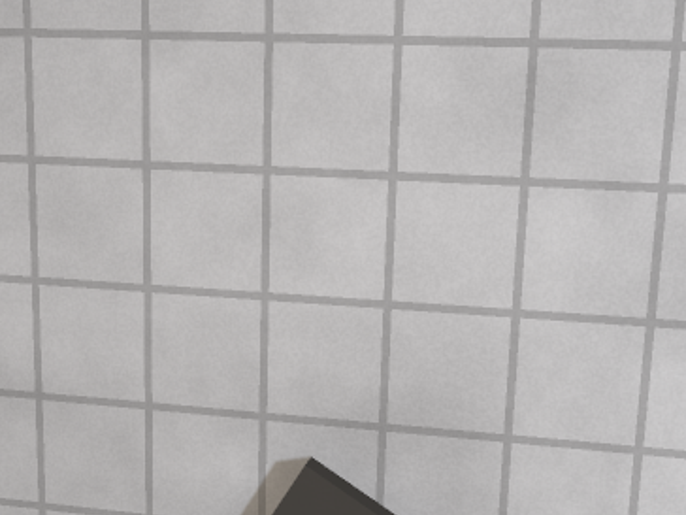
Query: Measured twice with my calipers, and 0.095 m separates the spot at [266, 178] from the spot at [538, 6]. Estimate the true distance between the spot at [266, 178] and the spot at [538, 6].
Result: 0.095 m
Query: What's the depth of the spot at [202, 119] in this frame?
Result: 0.26 m
